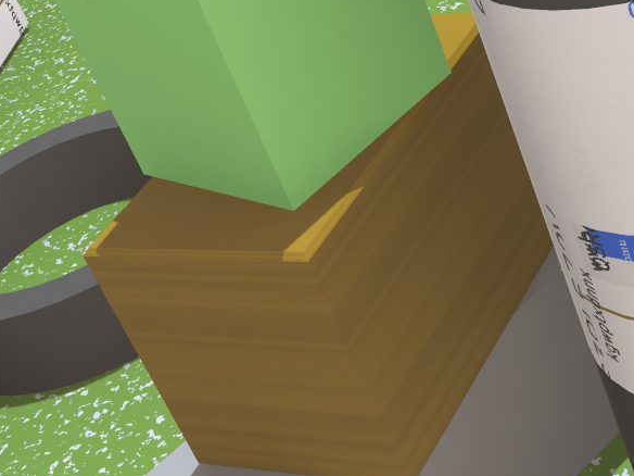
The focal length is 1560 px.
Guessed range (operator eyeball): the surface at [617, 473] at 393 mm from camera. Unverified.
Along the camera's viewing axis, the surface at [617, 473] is 301 mm out.
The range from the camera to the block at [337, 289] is 236 mm.
